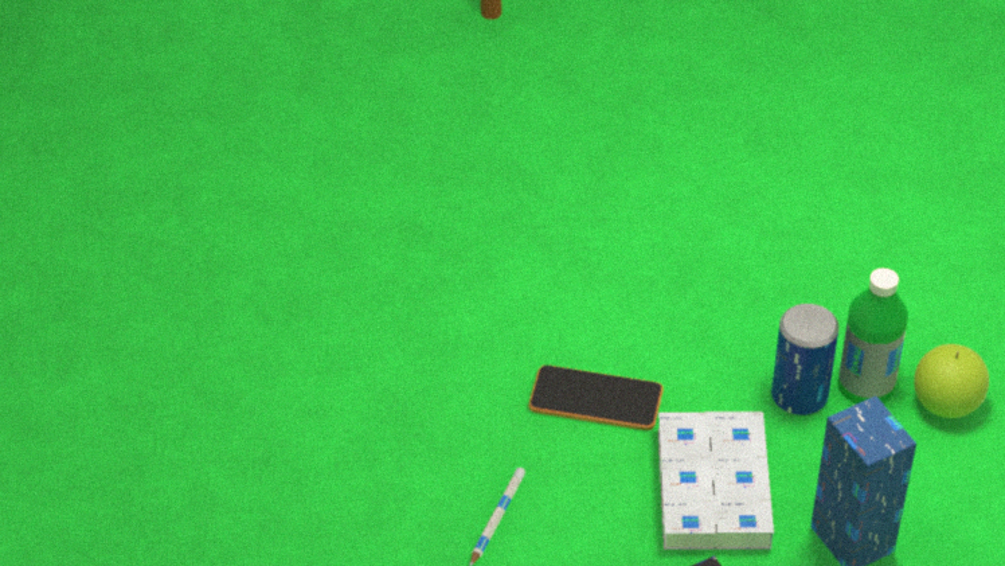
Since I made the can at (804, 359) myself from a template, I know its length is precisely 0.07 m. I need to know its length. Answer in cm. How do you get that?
Physical size = 7.0 cm (given)
There's nothing to calculate: the length is 7.0 cm.
